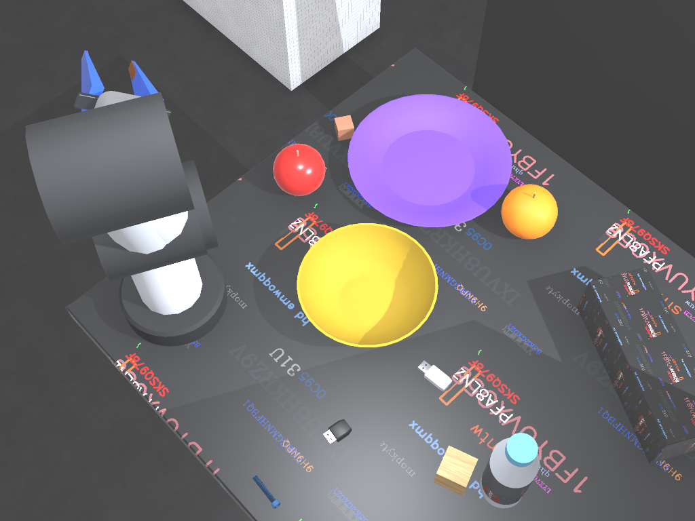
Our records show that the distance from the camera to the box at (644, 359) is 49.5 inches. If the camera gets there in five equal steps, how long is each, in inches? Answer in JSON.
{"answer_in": 9.9}
